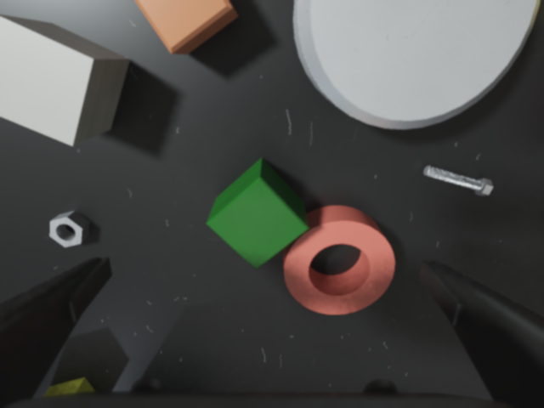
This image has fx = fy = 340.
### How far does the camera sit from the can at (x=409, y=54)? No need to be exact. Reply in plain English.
The can at (x=409, y=54) sits about 0.12 metres away.

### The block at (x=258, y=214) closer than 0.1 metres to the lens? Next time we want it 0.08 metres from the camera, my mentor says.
nope

